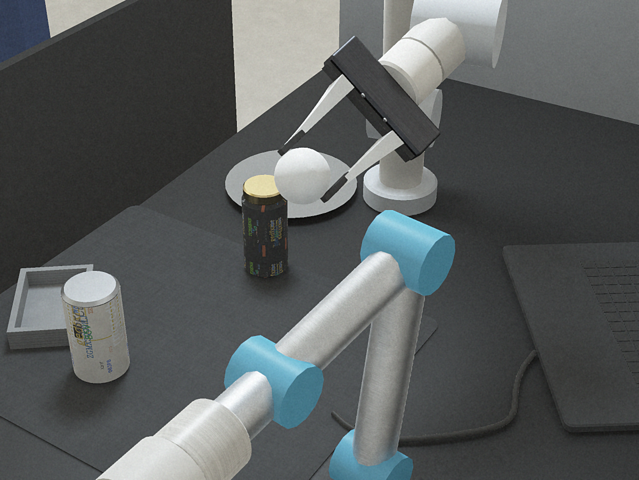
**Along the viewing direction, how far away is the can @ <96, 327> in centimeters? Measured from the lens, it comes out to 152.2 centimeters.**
152.2 centimeters

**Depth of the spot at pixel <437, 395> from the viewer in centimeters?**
158.1 centimeters

